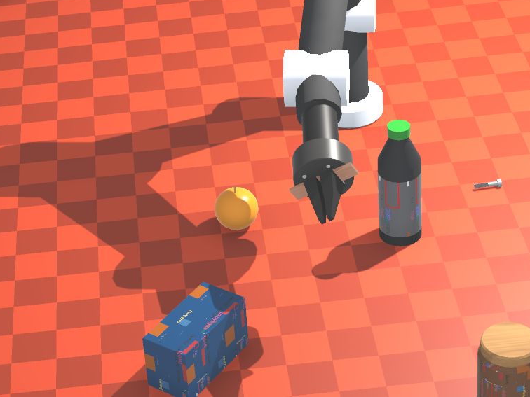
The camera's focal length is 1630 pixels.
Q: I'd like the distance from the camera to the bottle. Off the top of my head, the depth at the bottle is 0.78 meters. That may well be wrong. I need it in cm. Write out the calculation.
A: Actual size ≈ 5.6 cm
Endpoints: (378, 183), (421, 182)
Apparent size = √((421 − 378)² + (183 − 182)²) = 43 px
Distance from the camera = focal length × actual size ÷ apparent size = 1630 × 5.6 ÷ 43 = 212.3 cm
